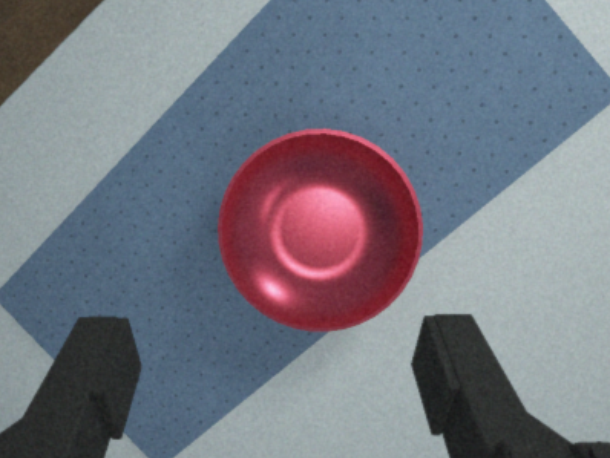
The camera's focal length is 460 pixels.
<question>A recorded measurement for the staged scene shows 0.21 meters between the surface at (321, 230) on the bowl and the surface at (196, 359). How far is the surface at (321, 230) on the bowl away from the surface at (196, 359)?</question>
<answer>0.21 meters</answer>
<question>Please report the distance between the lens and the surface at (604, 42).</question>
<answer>0.45 meters</answer>
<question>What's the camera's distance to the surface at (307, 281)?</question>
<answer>0.49 meters</answer>
